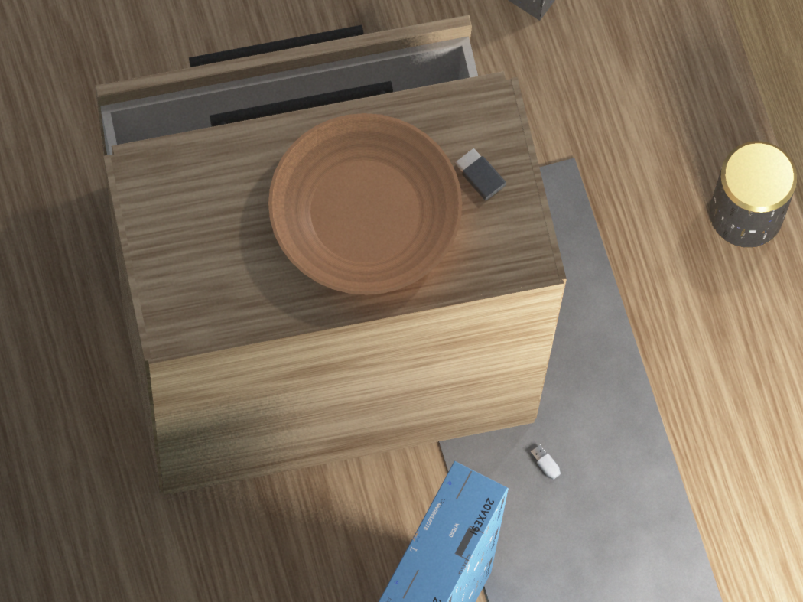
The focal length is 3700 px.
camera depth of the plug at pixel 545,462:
359 centimeters
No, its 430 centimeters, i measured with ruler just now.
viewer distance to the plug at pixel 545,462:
430 centimeters
